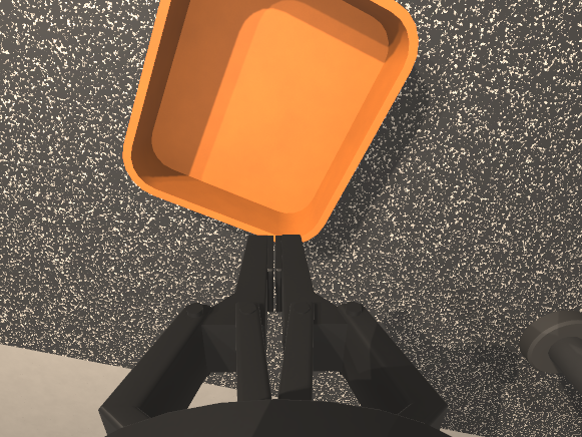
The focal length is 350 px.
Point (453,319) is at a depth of 44.7 centimetres.
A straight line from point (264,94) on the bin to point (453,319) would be 35.2 centimetres long.
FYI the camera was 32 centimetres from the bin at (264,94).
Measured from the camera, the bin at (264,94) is 32 centimetres away.
